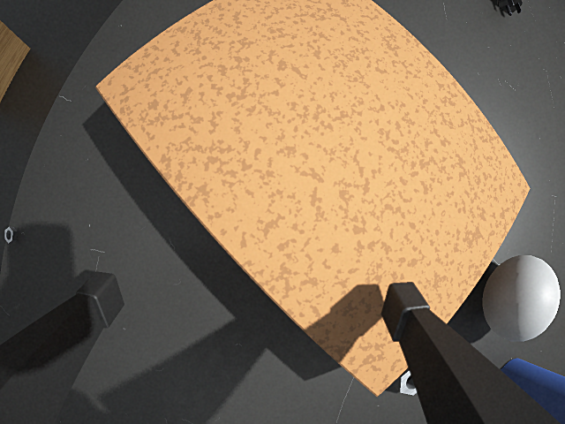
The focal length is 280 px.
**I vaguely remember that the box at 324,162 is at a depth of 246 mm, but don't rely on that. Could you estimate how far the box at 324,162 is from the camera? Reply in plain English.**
101 mm.

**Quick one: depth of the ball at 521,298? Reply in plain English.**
It's 102 mm away.

